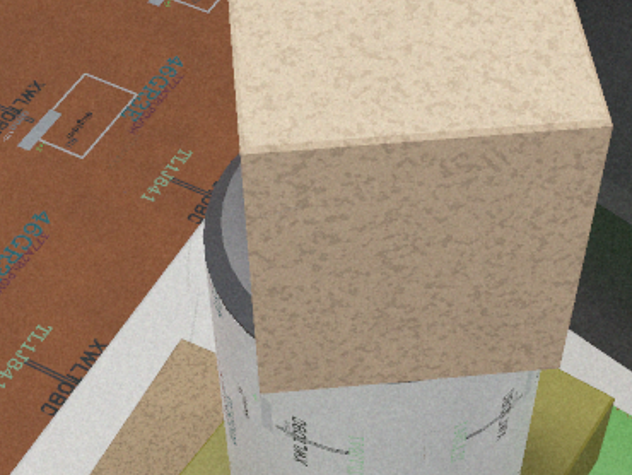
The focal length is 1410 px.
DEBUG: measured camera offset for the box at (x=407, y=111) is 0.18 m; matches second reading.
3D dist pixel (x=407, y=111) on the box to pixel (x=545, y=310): 0.046 m
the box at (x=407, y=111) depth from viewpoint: 0.18 m
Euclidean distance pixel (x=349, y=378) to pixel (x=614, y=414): 0.223 m
